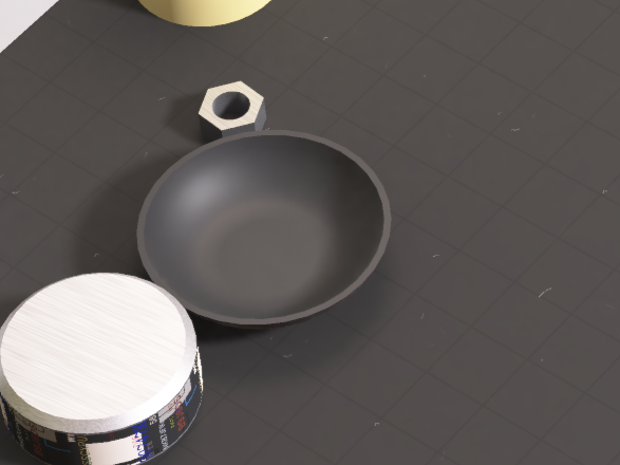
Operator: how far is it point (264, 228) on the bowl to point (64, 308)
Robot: 11cm
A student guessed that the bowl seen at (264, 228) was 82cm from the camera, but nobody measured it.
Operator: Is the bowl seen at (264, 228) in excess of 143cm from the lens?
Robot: yes
